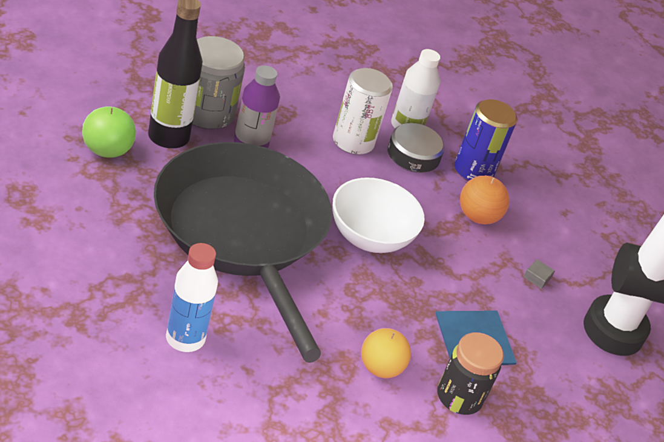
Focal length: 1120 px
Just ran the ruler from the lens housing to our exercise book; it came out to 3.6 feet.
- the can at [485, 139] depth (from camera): 5.5 feet.
